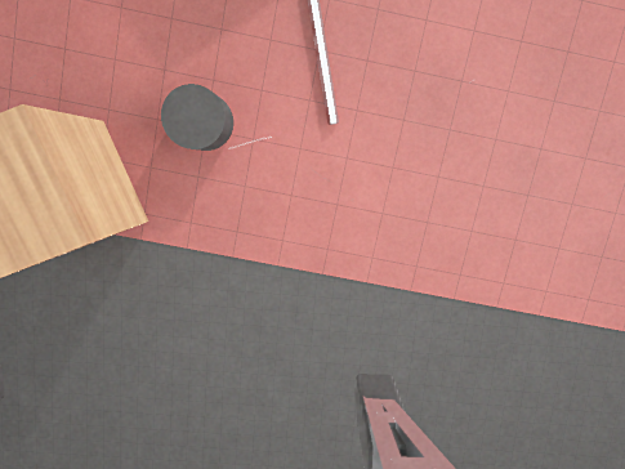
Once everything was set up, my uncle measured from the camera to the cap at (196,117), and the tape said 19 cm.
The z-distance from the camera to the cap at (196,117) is 19 cm.
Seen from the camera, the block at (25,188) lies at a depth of 15.8 cm.
